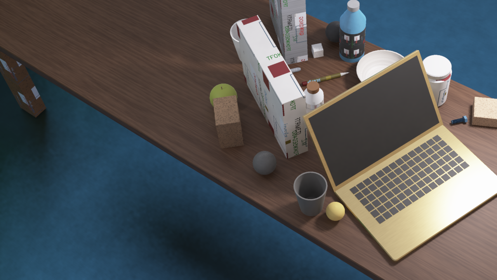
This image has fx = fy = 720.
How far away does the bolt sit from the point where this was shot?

roughly 1.75 metres

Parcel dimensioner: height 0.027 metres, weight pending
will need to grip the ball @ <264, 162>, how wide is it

roughly 0.05 metres

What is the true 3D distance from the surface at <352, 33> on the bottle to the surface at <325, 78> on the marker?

roughly 0.14 metres

